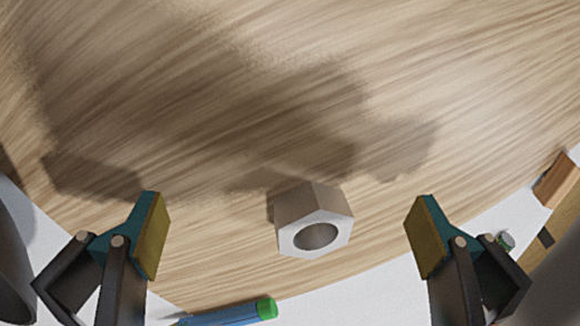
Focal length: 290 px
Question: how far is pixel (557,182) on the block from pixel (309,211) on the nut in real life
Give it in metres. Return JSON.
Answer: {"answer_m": 0.219}

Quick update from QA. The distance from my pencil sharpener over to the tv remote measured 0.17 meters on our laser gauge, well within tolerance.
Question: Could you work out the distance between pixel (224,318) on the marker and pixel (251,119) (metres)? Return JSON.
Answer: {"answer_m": 0.156}

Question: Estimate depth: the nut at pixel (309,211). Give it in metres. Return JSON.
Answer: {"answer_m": 0.111}

